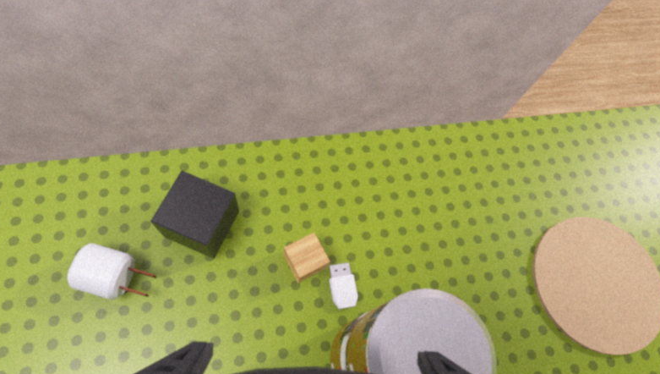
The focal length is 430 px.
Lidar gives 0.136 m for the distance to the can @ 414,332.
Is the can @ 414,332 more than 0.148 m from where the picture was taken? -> no
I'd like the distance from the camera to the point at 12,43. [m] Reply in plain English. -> The camera is 0.507 m from the point at 12,43.
